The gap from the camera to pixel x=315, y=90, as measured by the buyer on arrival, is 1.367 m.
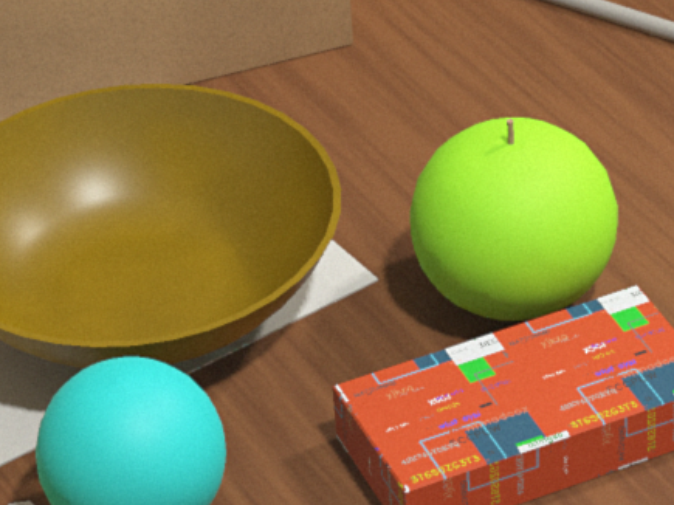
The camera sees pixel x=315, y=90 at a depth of 1.367 m.
